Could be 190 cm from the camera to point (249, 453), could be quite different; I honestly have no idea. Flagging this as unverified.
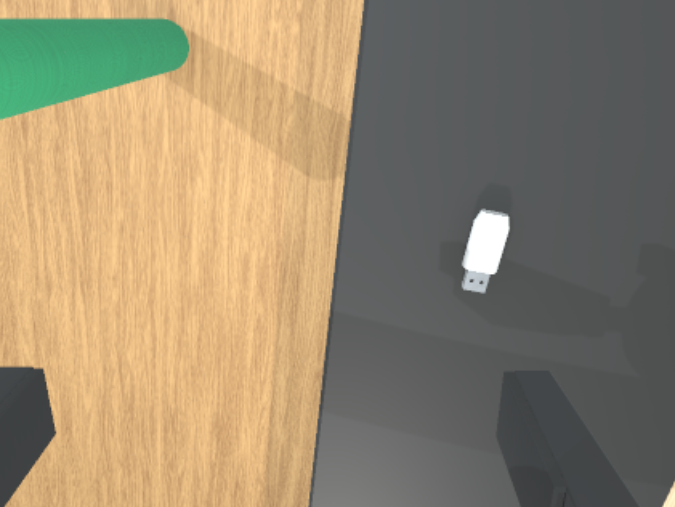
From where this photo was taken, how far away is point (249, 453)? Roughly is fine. Point (249, 453) has a depth from the camera of 137 cm.
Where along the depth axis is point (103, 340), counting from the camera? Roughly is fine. The camera depth at point (103, 340) is 127 cm.
